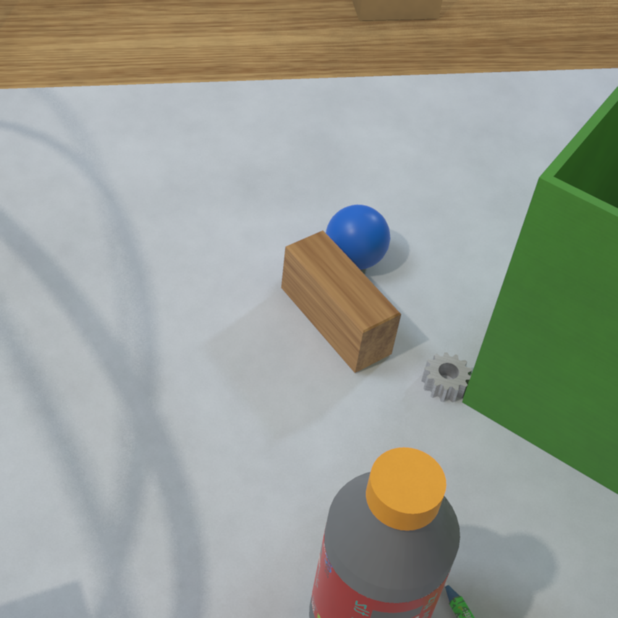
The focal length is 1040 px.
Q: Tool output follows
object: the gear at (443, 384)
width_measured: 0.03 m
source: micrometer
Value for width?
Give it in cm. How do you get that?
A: Physical size = 3.0 cm (as stated)
No estimate is needed, so the answer is 3.0 cm.
